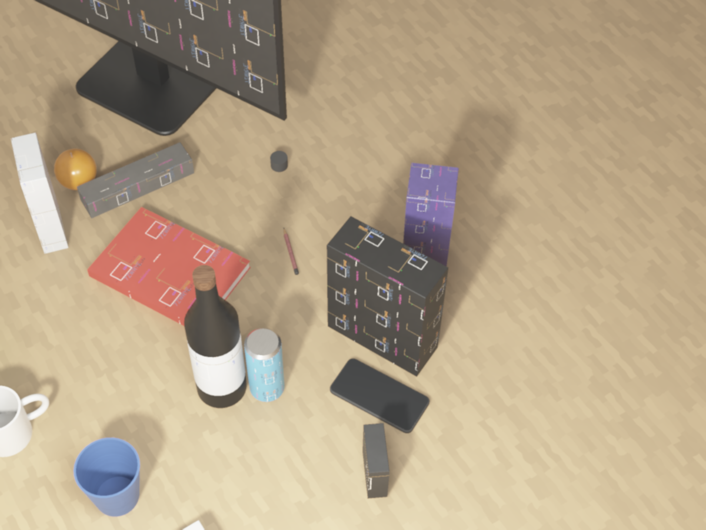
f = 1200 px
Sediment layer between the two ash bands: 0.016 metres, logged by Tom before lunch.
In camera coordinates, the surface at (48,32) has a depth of 2.24 metres.
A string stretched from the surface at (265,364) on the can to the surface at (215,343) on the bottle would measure 0.1 metres.
